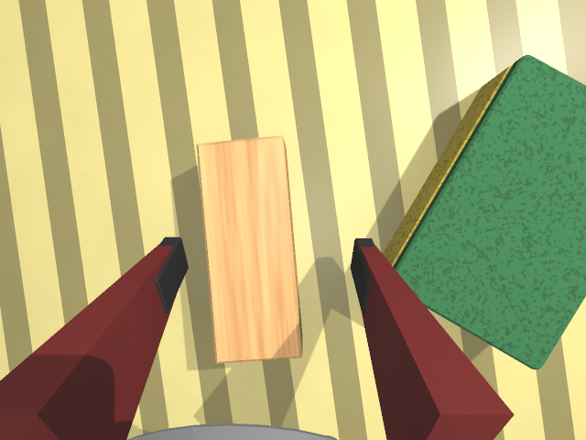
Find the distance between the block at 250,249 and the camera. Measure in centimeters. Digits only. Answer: 13
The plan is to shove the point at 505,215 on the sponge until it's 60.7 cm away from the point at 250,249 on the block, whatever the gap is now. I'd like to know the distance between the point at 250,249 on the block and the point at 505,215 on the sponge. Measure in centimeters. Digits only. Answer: 11
